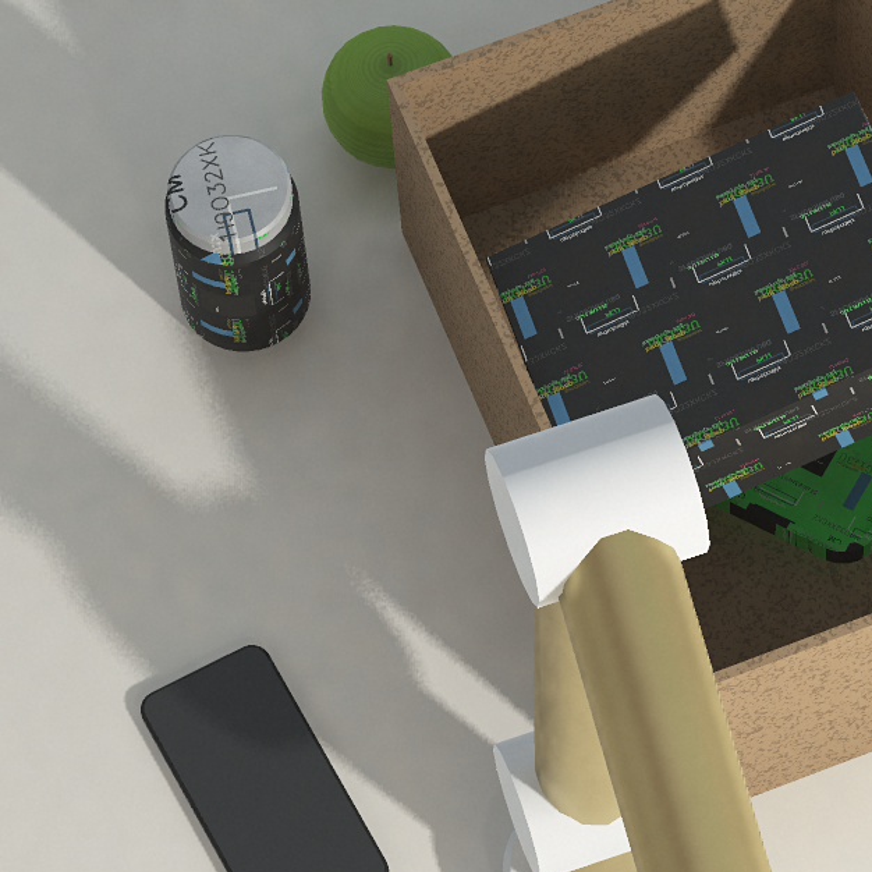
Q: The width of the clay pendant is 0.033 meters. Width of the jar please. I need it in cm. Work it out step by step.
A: Depth ≈ 291.2 cm
Edges: (173, 253), (302, 232)
Span in the image = √((302 - 173)² + (253 - 232)²) = 131 px
Focal length ≈ 5530 px
Real span = depth · span in the image / focal length = 291.2 · 131 / 5530 = 6.9 cm
